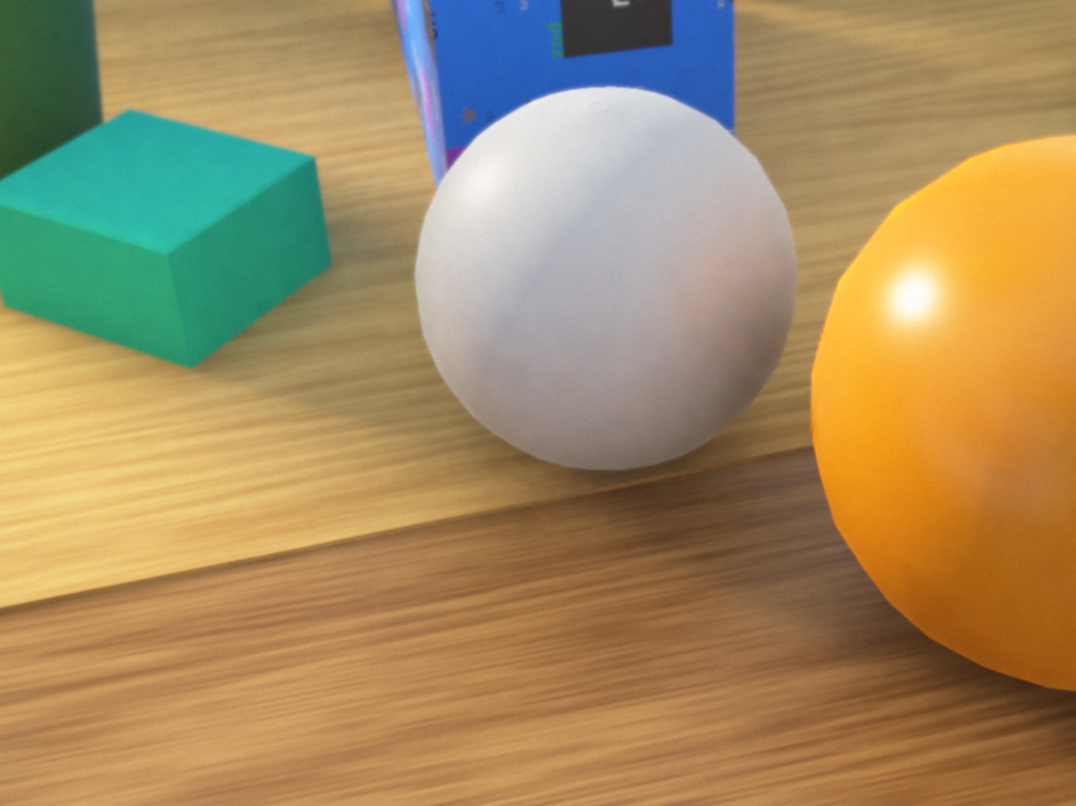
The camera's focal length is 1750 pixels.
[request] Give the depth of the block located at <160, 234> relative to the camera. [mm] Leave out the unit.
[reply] 332
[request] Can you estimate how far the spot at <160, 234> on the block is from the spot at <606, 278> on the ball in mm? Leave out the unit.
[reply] 107
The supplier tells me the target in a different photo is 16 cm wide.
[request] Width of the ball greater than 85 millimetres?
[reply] No.
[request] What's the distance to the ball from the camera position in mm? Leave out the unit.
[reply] 268
